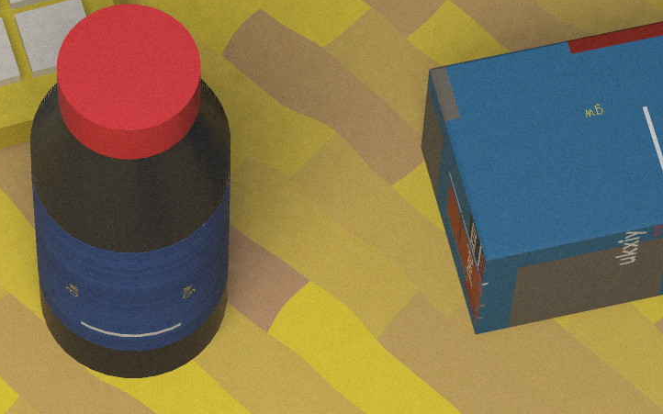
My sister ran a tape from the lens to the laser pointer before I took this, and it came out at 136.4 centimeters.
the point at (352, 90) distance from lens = 101.7 centimeters.
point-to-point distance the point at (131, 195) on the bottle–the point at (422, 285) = 10.9 centimeters.
